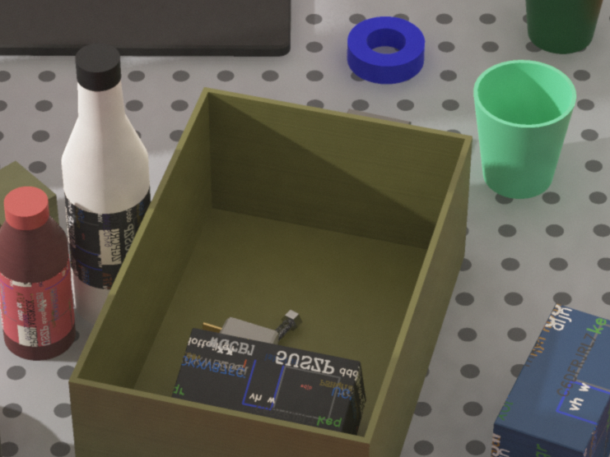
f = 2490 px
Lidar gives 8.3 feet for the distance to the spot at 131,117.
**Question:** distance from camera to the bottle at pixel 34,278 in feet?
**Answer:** 7.3 feet

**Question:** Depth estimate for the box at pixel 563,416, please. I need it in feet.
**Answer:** 6.9 feet

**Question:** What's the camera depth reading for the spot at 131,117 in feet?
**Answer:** 8.3 feet

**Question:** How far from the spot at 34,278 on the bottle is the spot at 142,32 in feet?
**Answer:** 1.5 feet

